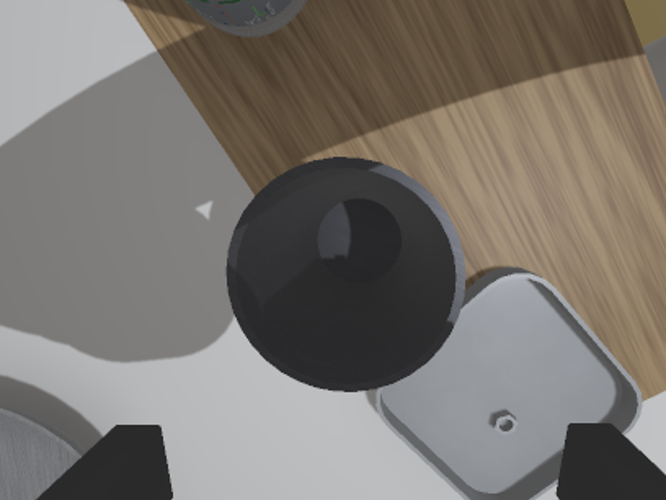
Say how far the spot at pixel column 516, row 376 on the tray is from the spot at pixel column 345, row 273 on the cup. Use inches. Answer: Around 4.8 inches, point to point.
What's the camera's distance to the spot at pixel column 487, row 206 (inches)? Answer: Depth: 9 inches.
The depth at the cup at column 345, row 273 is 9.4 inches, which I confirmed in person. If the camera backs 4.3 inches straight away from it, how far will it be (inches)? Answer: Going by the figure you gave, it's 13.7 inches.
